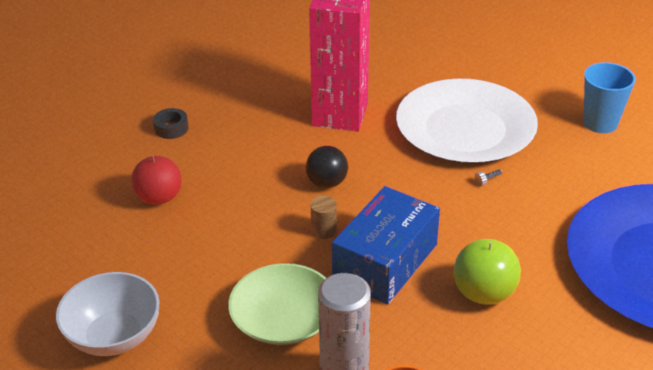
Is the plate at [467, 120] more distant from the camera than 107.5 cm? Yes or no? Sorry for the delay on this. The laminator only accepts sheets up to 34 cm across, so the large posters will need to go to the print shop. Yes
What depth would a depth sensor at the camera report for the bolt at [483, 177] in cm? 132.4 cm
